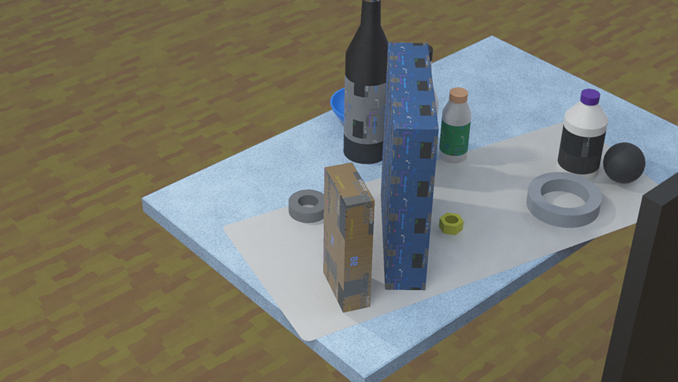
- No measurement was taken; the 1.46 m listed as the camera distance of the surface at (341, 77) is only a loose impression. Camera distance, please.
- ~3.68 m
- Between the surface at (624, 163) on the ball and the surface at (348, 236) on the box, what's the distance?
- ~0.54 m
